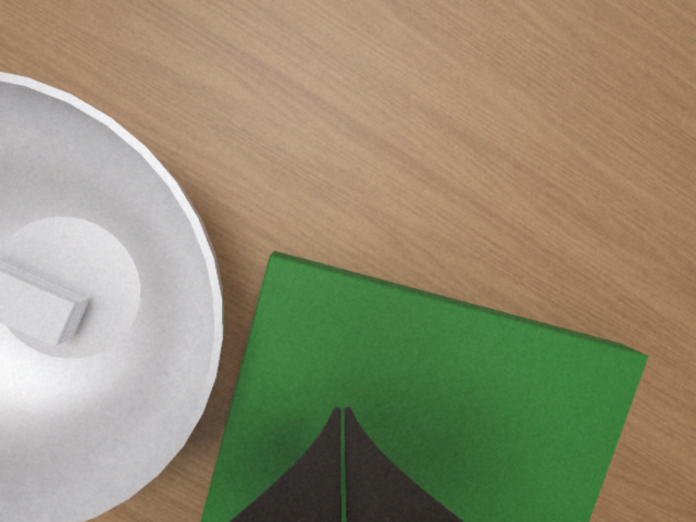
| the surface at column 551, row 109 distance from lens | 234mm |
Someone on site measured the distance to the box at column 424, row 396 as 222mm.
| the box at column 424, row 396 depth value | 222mm |
